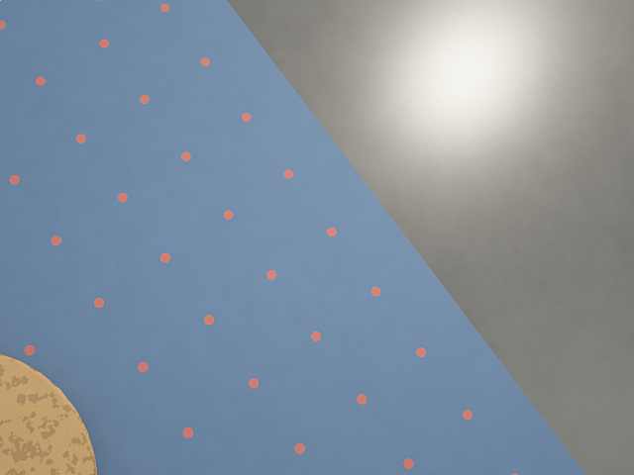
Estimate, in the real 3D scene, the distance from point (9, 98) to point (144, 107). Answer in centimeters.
4.9 cm
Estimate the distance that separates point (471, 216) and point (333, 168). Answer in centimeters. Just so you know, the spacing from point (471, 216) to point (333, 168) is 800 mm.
80 cm
